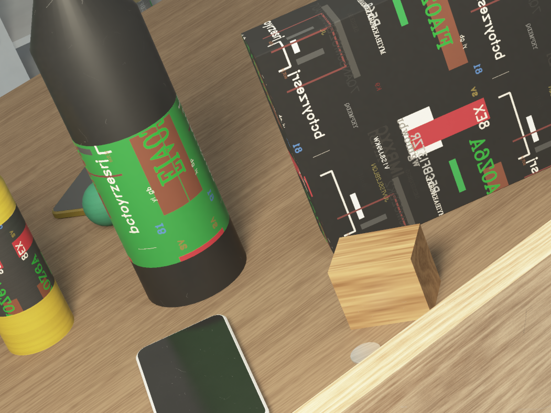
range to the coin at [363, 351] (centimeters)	110
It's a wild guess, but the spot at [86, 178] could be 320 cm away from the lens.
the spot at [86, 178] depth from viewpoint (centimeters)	149
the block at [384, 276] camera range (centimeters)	110
